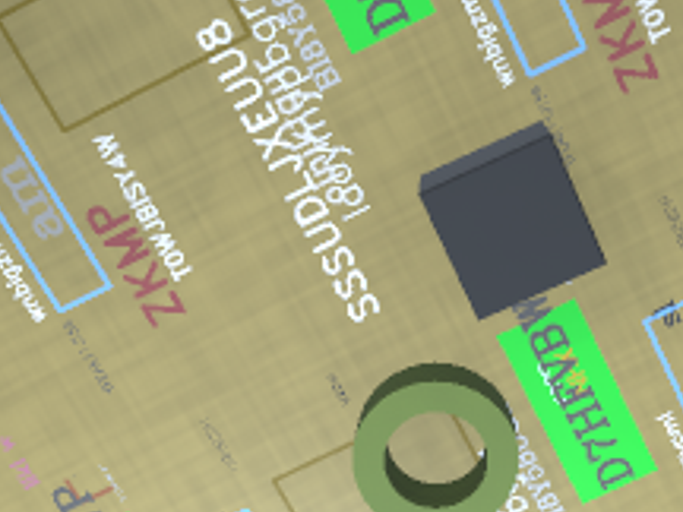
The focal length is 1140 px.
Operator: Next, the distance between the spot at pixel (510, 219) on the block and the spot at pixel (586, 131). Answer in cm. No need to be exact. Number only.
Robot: 5
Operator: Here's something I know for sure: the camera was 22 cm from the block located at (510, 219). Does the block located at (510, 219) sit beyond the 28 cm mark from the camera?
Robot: Nope
